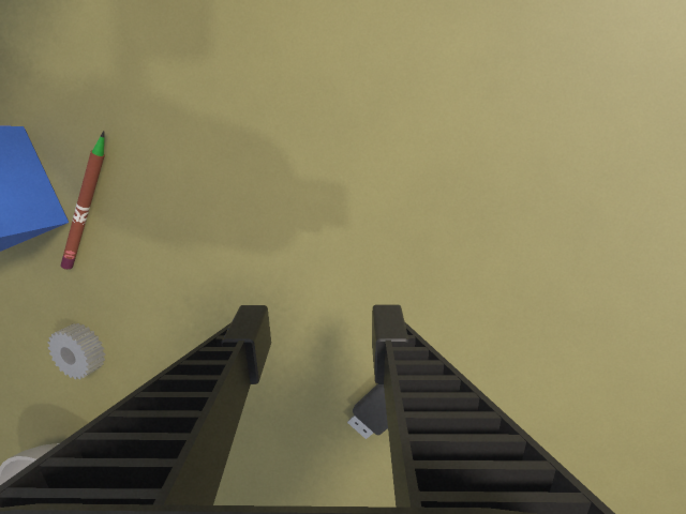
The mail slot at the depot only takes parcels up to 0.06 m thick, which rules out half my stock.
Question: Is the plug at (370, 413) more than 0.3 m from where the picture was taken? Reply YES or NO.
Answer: NO

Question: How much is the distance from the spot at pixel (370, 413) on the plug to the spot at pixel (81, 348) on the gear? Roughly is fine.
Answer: Around 0.21 m

